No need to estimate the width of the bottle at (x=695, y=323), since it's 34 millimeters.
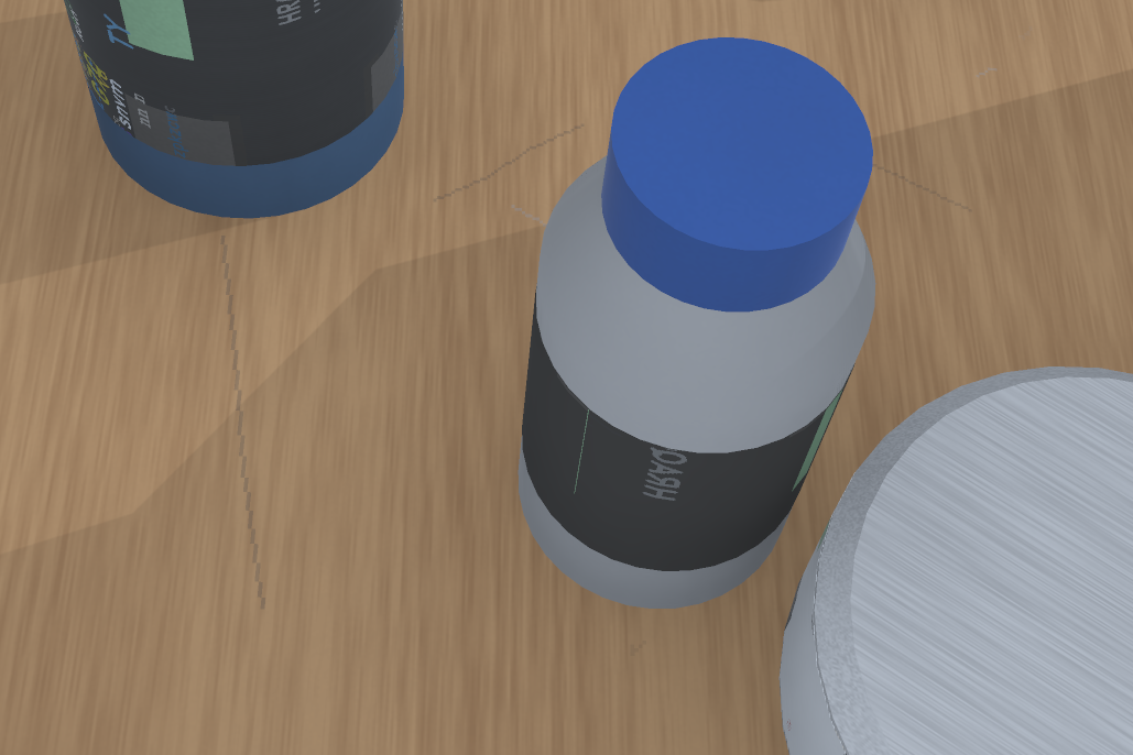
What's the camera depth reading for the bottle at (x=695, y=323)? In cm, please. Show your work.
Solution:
Physical size: about 3.4 cm (from the question)
Edge pixels: (534, 303), (863, 343)
Size in the image = sqrt((863 - 534)^2 + (343 - 303)^2) = 331 px
Focal length: about 1700 px
Distance from the camera = focal length * physical size / size in the image = 1700 * 3.4 / 331 = 17.5 cm
